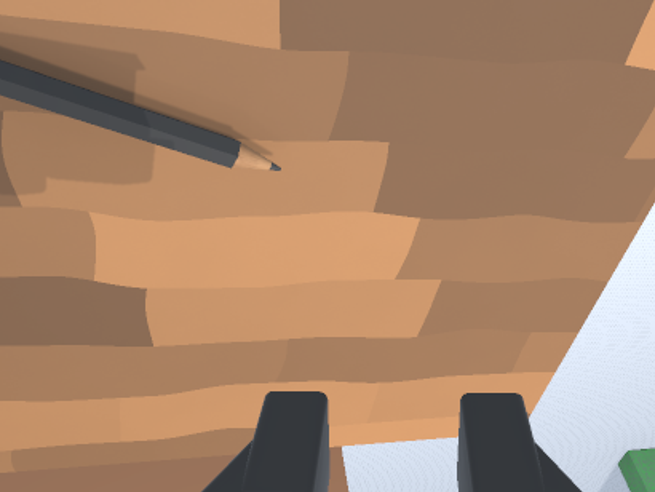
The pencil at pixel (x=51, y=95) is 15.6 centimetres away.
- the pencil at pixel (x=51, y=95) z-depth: 15.6 centimetres
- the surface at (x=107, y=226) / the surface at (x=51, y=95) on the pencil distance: 4.7 centimetres
